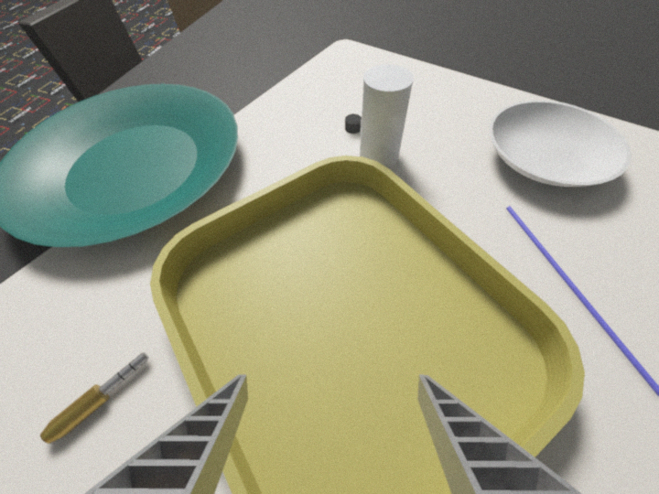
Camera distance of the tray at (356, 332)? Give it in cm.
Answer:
~20.8 cm
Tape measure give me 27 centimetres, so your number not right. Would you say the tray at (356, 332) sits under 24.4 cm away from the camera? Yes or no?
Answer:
no
